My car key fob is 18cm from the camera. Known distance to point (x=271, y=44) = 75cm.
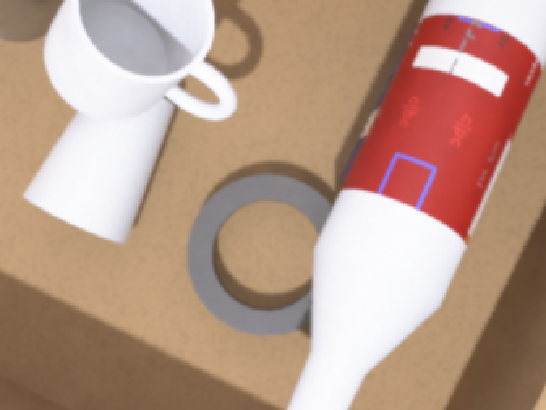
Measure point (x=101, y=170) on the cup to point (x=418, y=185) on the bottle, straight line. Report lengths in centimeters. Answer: 25.3 cm
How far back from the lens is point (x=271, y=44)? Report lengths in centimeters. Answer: The stated value is 75 cm.
